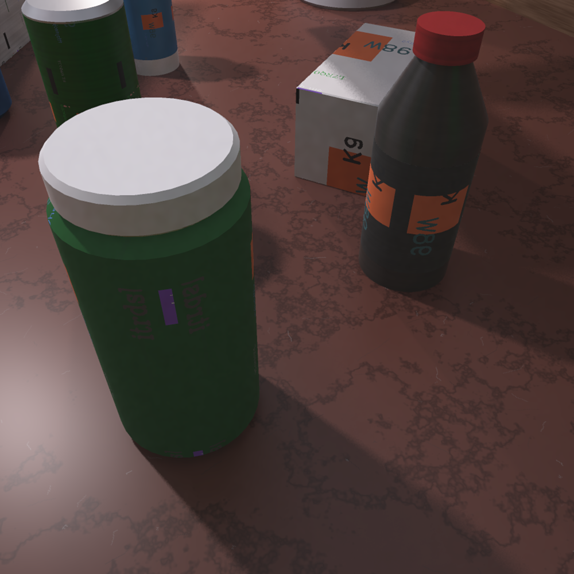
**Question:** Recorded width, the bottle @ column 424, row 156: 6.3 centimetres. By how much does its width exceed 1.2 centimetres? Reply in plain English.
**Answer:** Going by the figure you gave, it's 5.1 centimetres.

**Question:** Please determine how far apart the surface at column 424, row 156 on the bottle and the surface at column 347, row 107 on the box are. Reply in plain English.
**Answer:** 13 centimetres

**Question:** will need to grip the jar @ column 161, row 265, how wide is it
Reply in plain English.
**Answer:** 7.5 centimetres wide.

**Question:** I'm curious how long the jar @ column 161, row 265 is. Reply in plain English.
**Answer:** 17.9 centimetres end to end.

